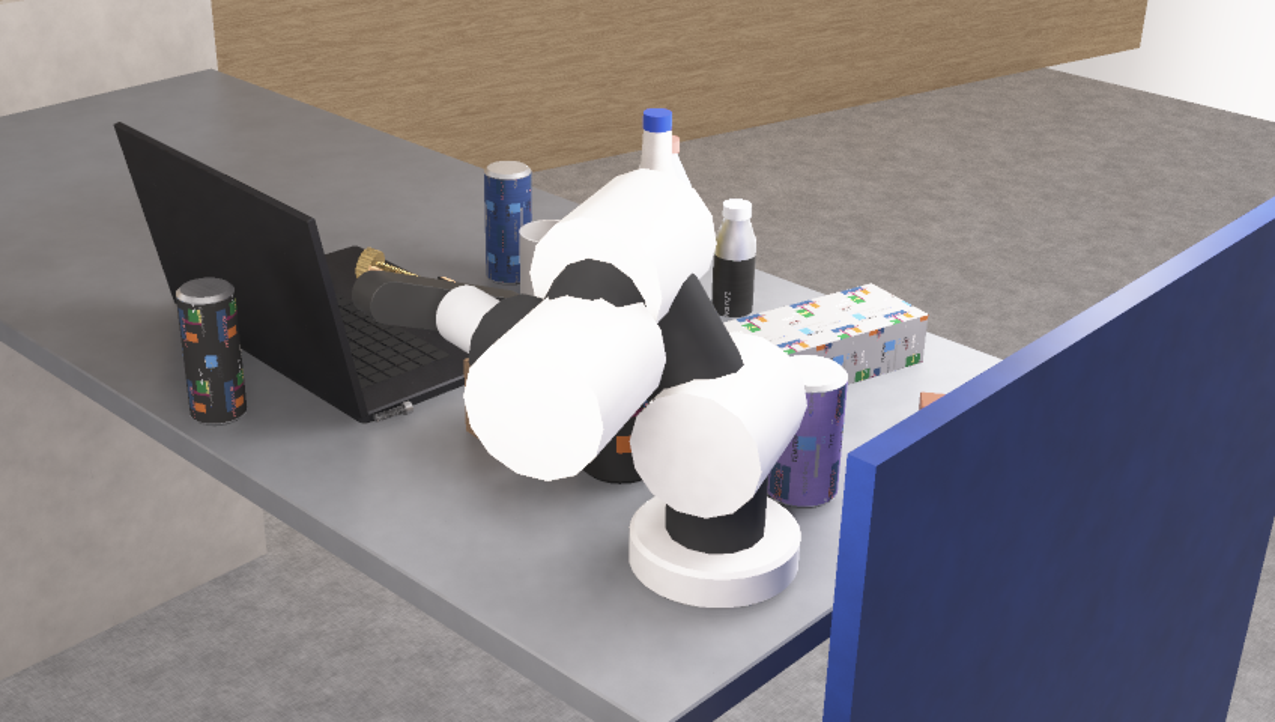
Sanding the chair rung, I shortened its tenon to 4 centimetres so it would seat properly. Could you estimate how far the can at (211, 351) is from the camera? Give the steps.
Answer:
Real span ≈ 14.0 cm
Opposite edges: (203, 278), (219, 424)
Apparent span = √((219 − 203)² + (424 − 278)²) = 147 px
Focal length ≈ 1580 px
Distance = focal length × real span ÷ apparent span = 1580 × 14.0 ÷ 147 = 150.5 cm
